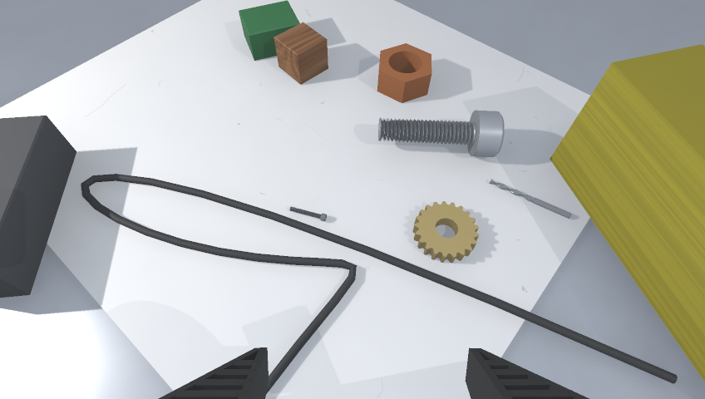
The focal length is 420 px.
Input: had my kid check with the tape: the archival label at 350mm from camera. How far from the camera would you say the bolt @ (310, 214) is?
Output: It's roughly 258mm from the lens.
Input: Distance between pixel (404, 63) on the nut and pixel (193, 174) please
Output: Approximately 178mm.
